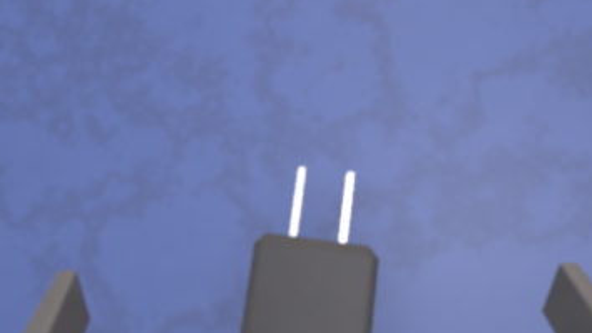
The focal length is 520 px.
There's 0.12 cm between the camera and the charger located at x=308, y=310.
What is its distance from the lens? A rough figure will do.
It looks closer to 0.12 m, so I'd double-check that 0.12 cm.
